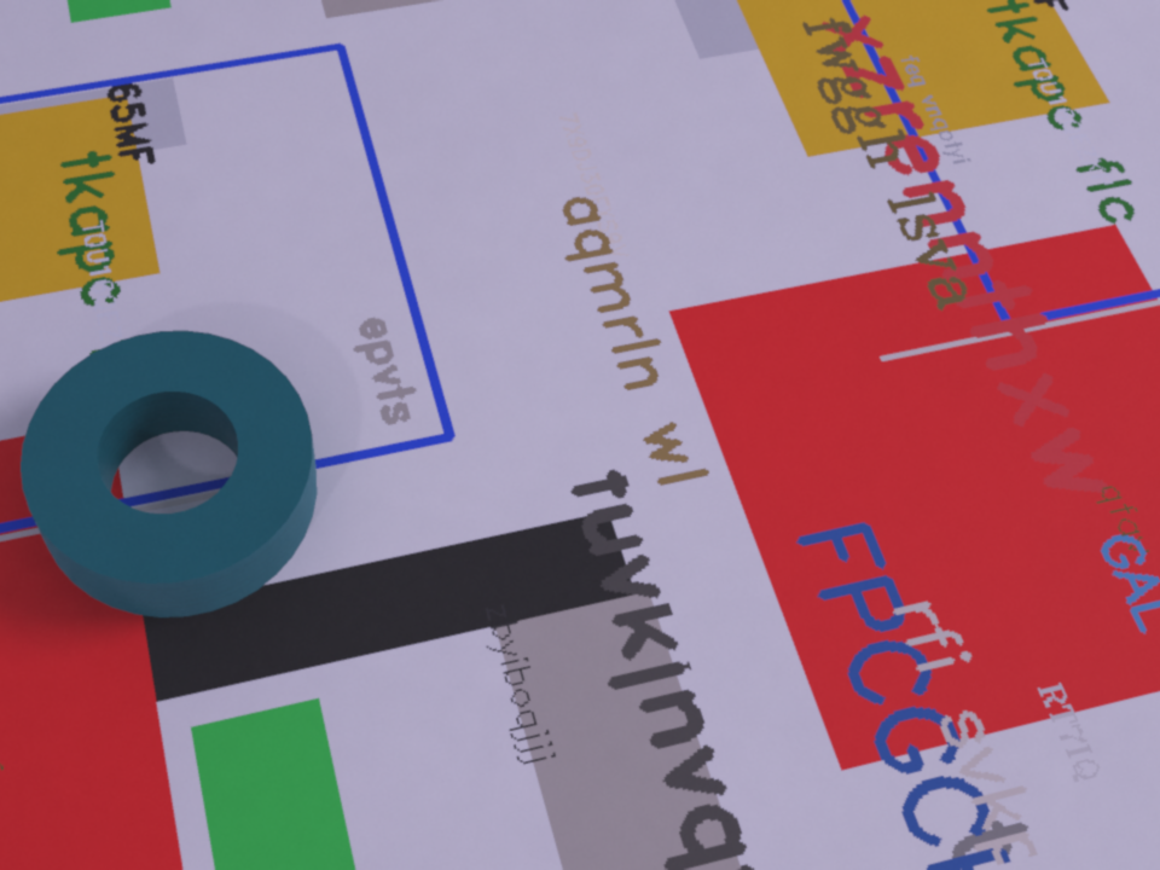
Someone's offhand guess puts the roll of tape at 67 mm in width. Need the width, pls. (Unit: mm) 65 mm
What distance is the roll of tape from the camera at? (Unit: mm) 361 mm
